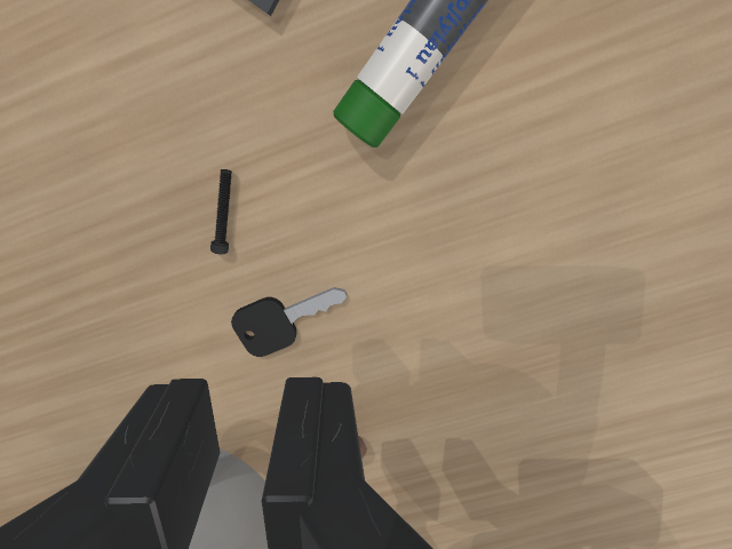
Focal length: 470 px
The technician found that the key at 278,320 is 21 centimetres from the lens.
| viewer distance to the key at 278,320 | 21 centimetres |
